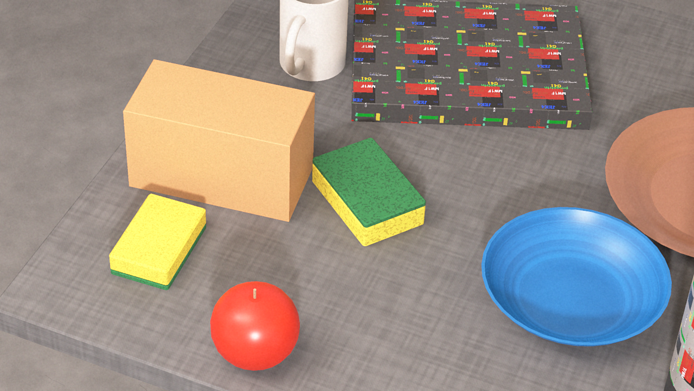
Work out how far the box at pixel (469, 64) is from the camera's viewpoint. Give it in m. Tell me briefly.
I'd say 1.73 m.
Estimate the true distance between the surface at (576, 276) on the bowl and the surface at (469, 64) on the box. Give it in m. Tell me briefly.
My estimate is 0.3 m.
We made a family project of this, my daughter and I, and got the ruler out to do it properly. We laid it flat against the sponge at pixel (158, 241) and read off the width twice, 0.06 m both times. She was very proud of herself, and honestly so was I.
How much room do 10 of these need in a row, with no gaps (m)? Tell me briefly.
That would be 0.6 m.
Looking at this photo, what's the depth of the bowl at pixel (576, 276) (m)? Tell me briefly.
1.44 m.
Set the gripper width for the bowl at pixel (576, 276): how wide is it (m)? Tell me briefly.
0.16 m wide.
